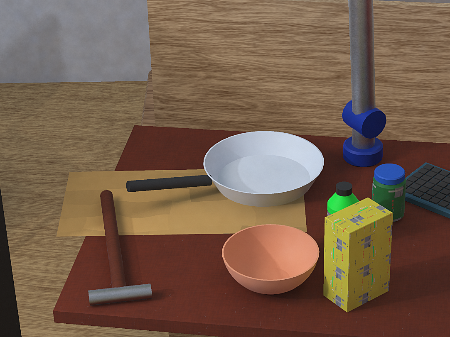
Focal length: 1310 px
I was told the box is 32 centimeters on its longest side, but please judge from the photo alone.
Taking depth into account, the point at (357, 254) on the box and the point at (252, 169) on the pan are 50 centimeters apart.
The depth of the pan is 265 centimeters.
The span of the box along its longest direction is 18 centimeters.
